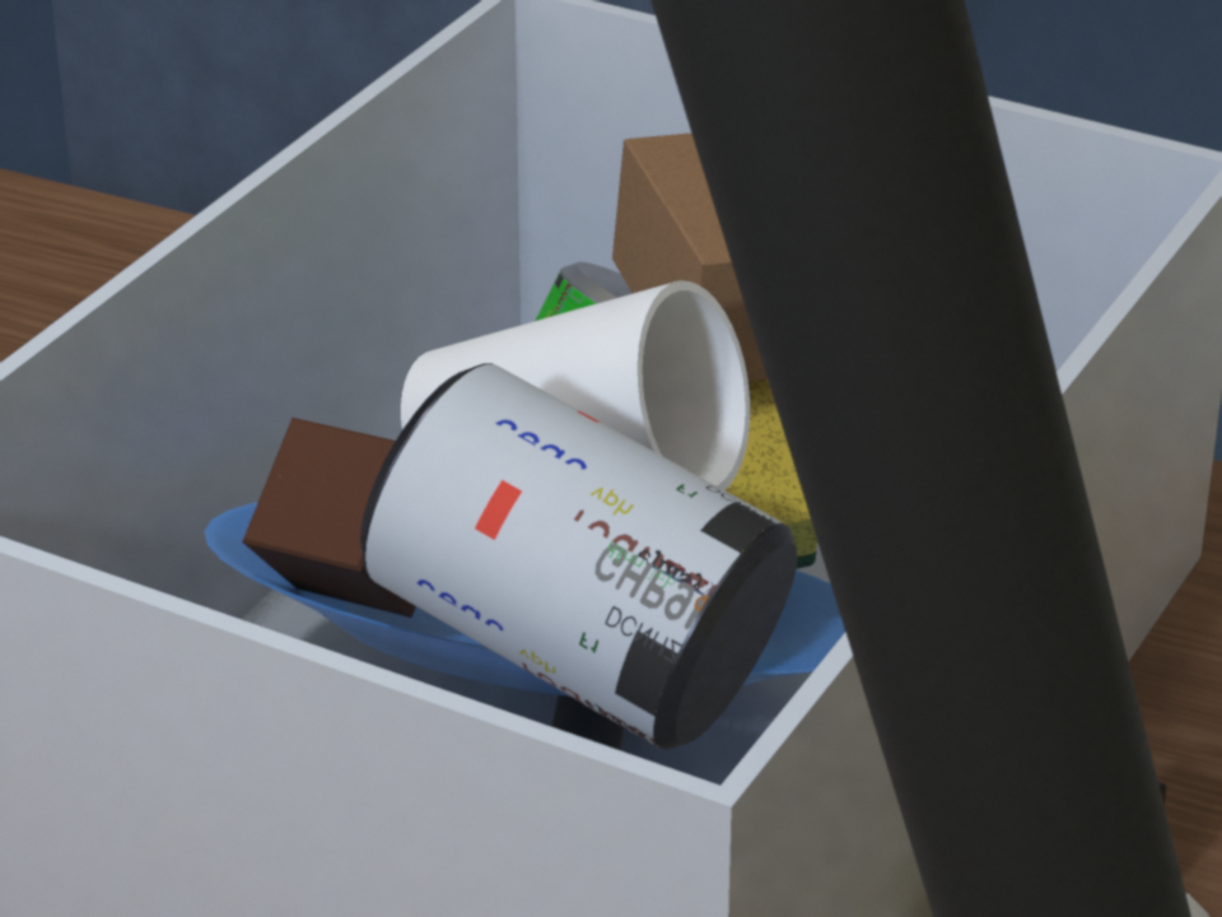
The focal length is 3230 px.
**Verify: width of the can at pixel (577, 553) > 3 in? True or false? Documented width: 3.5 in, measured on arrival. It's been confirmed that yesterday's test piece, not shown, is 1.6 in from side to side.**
True

